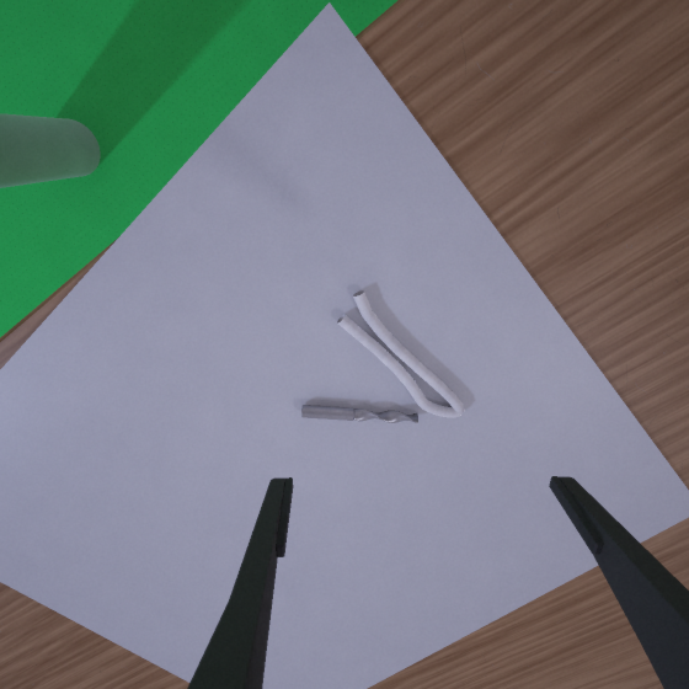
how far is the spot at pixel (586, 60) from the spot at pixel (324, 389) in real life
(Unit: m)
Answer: 0.196 metres
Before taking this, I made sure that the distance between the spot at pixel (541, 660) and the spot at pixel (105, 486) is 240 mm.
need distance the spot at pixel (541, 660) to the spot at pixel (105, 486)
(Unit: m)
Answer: 0.24 metres
